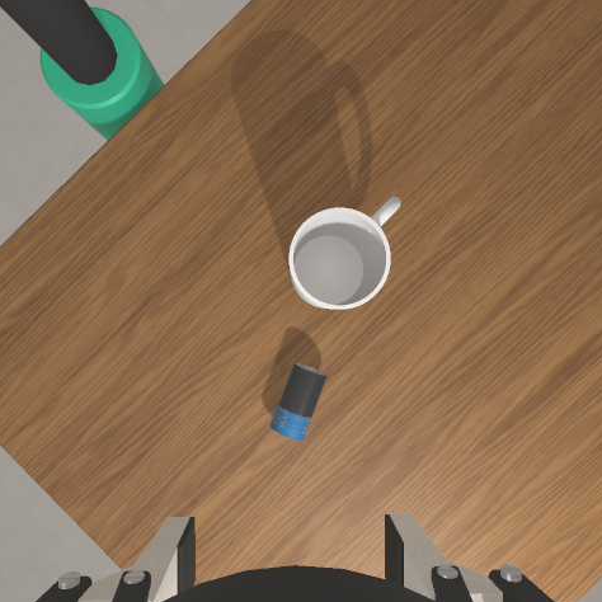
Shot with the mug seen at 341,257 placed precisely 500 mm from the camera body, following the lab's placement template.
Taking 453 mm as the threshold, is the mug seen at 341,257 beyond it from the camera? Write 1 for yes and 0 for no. 1
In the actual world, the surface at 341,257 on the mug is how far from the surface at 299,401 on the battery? Straight line: 162 mm.
